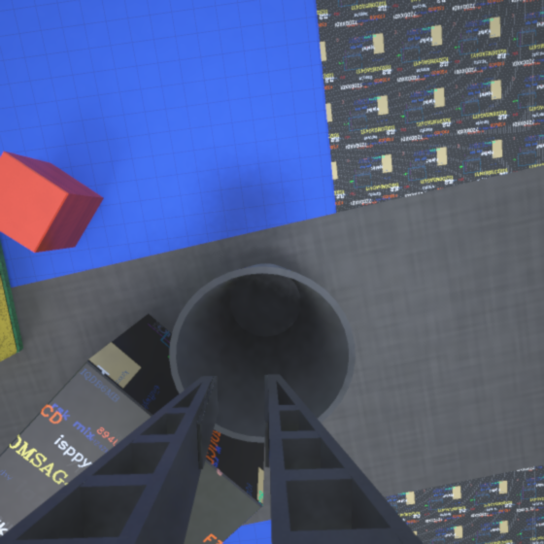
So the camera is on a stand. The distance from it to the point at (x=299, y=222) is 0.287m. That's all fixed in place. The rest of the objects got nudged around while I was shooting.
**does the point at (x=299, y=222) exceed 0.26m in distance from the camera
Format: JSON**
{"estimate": true}

